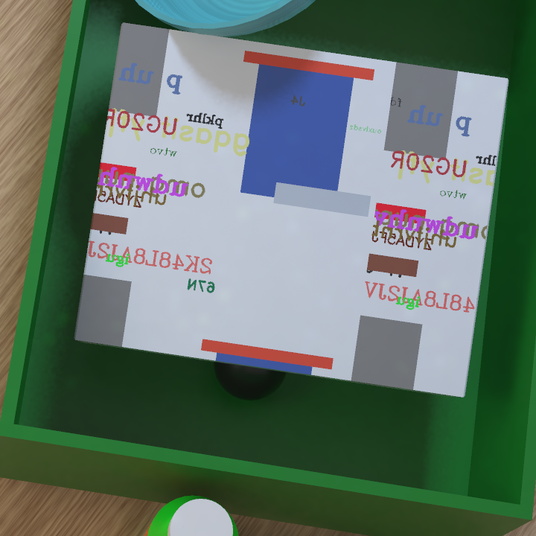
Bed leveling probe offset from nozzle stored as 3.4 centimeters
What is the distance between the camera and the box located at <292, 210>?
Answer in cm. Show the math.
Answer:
True span ≈ 19.7 cm
Opposite edges: (97, 182), (486, 238)
Apparent span = sqrt((486 - 97)^2 + (238 - 182)^2) = 393 px
Focal length ≈ 1910 px
Depth = focal length * true span / apparent span = 1910 * 19.7 / 393 = 95.7 cm
